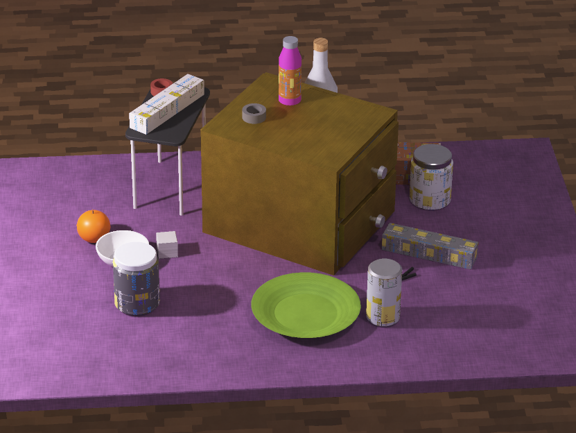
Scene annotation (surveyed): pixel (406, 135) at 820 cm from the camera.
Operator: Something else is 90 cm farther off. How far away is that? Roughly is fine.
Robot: 910 cm
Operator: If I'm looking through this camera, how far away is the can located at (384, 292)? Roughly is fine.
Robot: 529 cm
